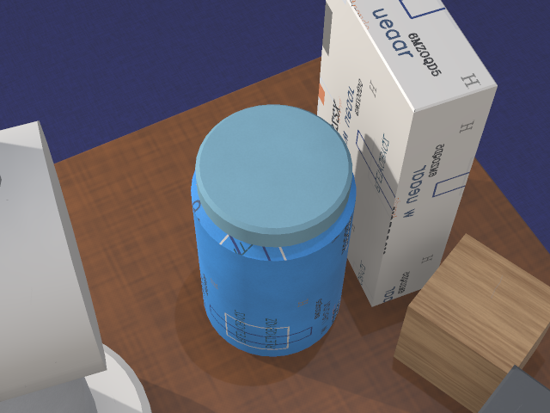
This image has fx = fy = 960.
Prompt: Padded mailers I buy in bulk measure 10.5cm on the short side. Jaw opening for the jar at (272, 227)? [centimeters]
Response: 7.5

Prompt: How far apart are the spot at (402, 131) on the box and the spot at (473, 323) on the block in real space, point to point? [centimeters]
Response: 11.5

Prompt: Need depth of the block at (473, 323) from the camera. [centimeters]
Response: 46.6

